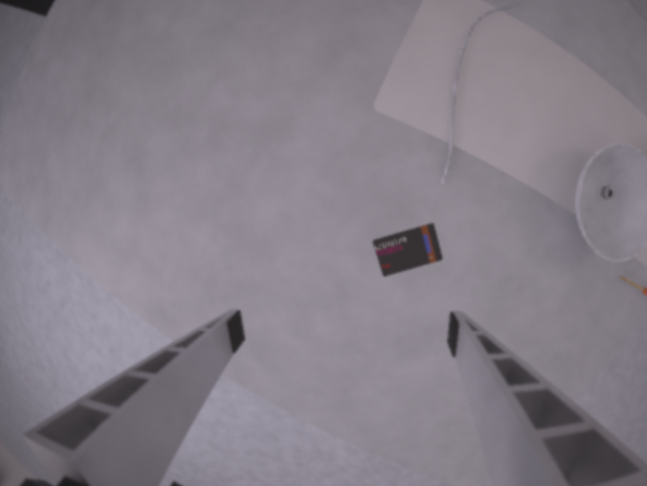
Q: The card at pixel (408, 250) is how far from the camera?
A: approximately 437mm
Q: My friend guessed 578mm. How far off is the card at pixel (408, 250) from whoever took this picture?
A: approximately 437mm
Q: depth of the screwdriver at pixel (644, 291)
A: approximately 382mm
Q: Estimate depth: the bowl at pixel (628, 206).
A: approximately 362mm
